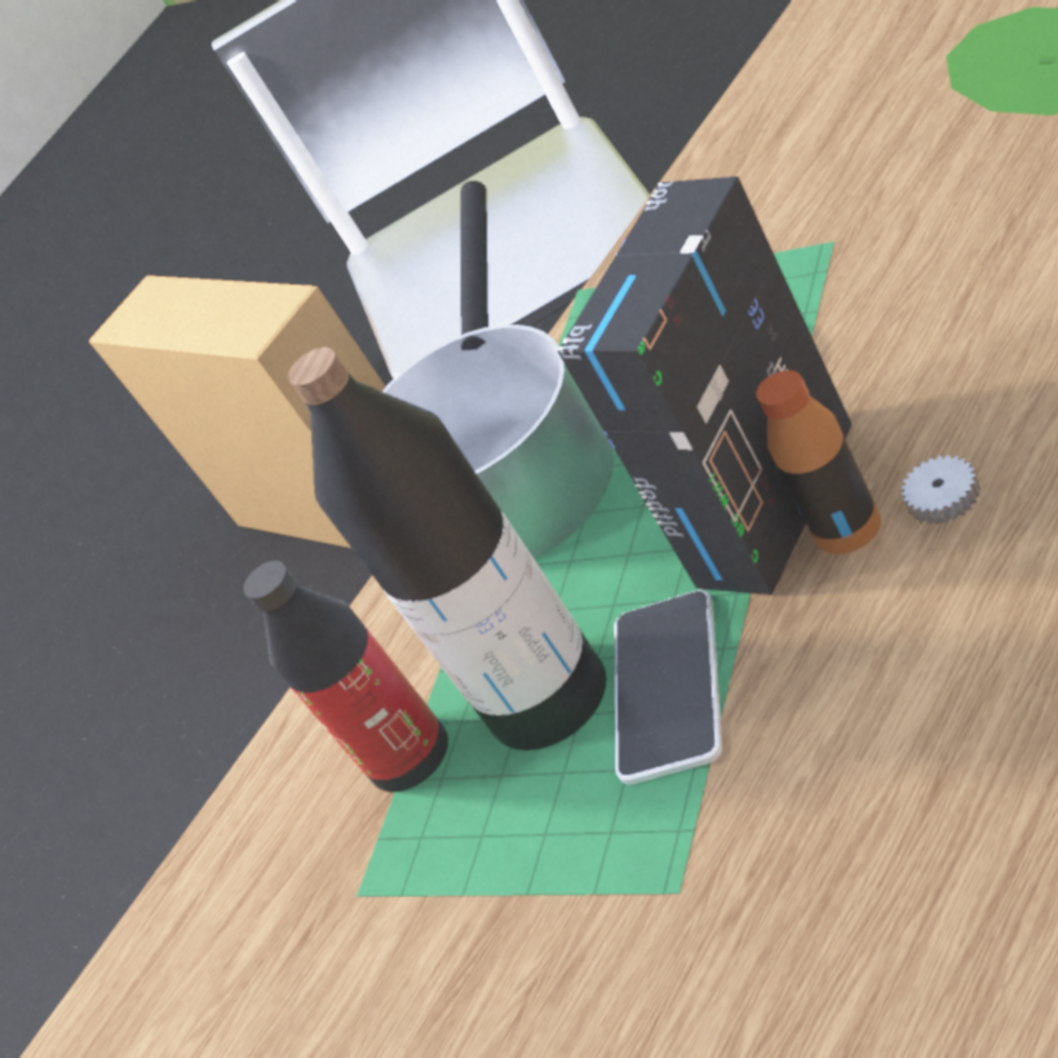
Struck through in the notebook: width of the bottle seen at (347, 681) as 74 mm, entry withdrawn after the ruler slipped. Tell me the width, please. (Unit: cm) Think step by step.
Depth ~ 113.8 cm
Edges: (304, 704), (378, 642)
Span in the image = sqrt((378 - 304)**2 + (704 - 642)**2) = 97 px
Focal length ~ 1780 px
True span = depth * span in the image / focal length = 113.8 * 97 / 1780 = 6.2 cm
